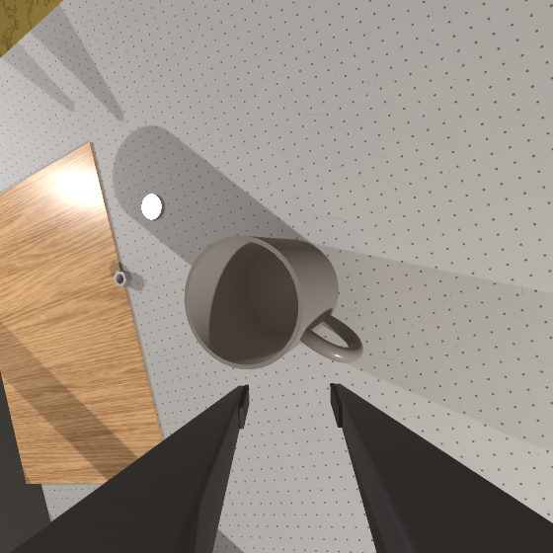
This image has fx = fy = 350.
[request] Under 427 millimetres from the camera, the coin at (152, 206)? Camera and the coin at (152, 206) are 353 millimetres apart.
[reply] Yes.
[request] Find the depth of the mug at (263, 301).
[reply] The distance between the lens and the mug at (263, 301) is 310 millimetres.
